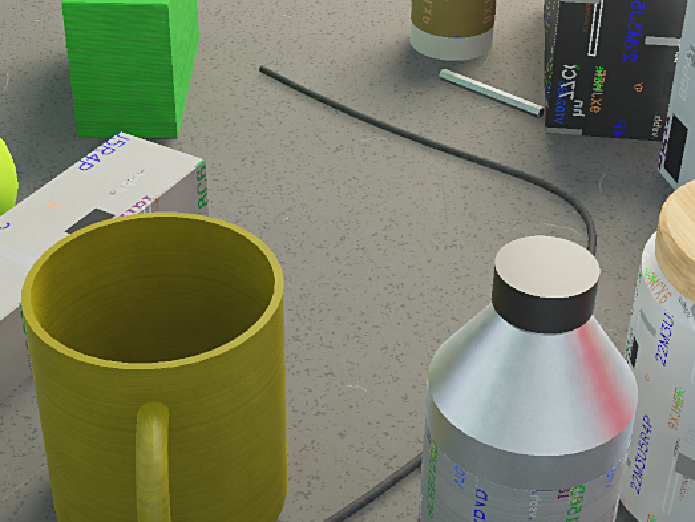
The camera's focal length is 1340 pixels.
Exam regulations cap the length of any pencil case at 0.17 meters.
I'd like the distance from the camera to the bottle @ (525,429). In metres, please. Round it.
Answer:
Approx. 0.38 meters
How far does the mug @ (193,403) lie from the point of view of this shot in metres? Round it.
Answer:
Approx. 0.43 meters
